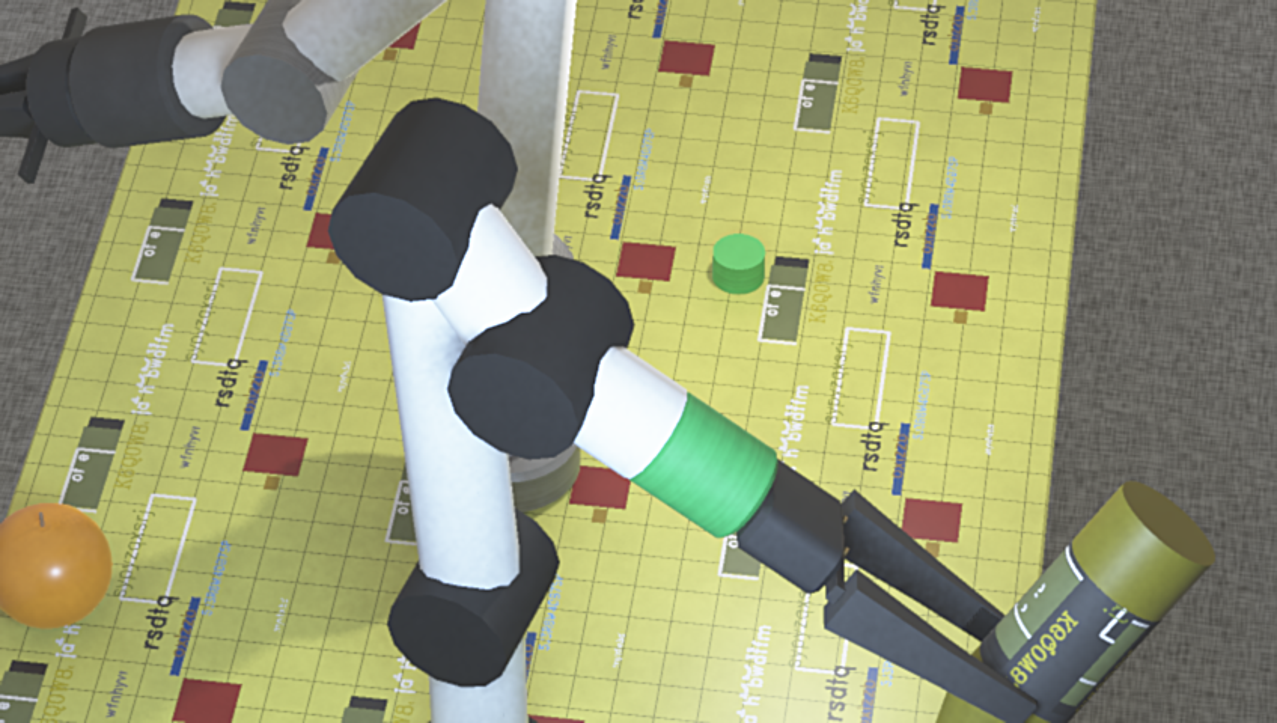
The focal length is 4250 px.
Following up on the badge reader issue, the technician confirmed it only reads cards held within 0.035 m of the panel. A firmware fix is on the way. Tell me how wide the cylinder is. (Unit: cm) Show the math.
Distance from the camera ≈ 270.7 cm
Edges: (713, 264), (764, 264)
Apparent size = 764 - 713 = 51 px
Physical size = distance from the camera * apparent size / focal length = 270.7 * 51 / 4250 = 3.2 cm
